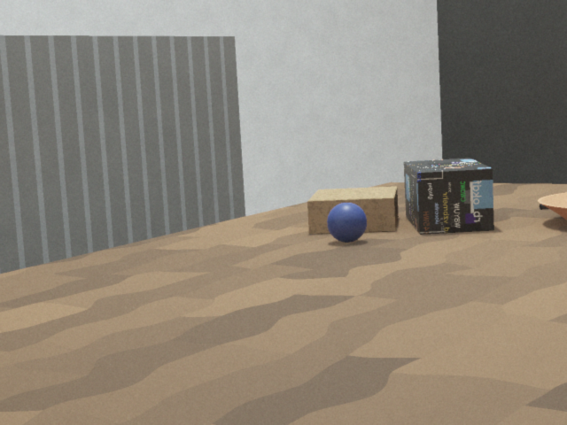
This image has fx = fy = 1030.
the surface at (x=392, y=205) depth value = 1.078 metres.
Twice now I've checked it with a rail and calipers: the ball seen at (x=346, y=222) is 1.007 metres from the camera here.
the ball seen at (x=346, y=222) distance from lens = 1.007 metres.
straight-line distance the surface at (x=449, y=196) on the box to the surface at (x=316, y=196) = 0.155 metres.
